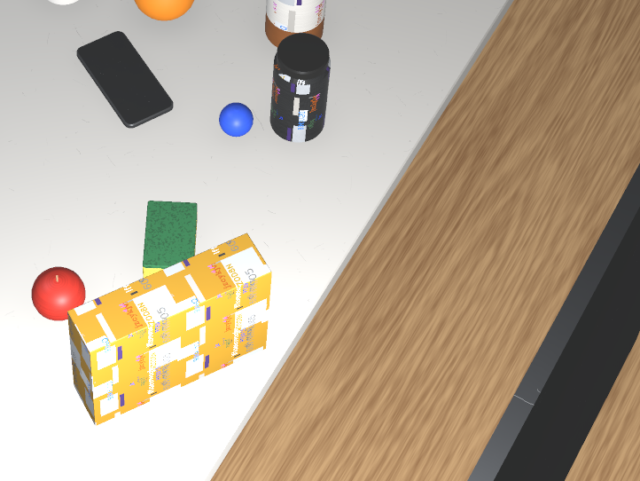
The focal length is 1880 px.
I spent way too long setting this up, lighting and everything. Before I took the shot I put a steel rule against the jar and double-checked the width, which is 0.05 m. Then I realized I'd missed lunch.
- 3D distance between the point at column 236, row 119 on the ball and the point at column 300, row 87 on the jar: 0.08 m
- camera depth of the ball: 1.75 m
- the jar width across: 0.05 m
